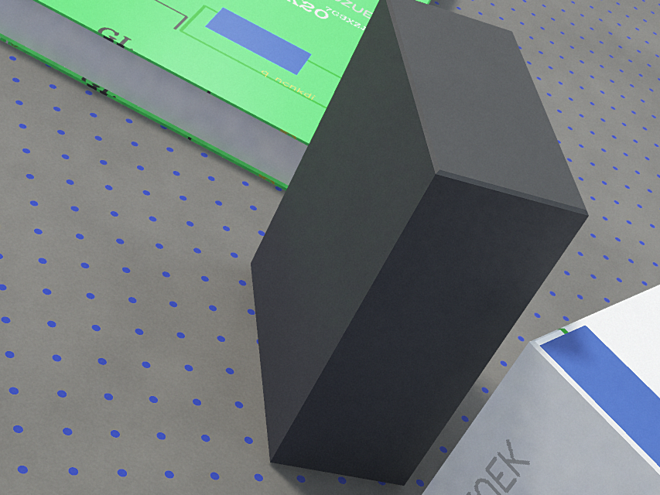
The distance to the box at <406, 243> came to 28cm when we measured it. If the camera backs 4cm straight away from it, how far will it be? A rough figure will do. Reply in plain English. It works out to 32cm.
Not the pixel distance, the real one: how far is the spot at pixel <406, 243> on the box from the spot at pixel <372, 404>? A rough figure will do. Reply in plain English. I get 5cm.
